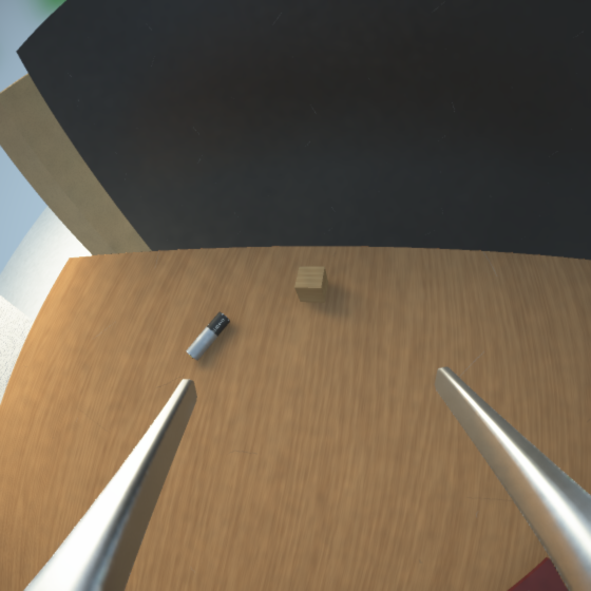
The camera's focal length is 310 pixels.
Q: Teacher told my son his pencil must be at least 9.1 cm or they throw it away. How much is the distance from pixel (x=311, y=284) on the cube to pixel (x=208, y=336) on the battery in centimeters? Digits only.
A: 10.6
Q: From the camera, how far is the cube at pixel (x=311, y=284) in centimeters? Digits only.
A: 26.6
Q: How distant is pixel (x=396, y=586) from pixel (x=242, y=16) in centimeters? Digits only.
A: 55.1
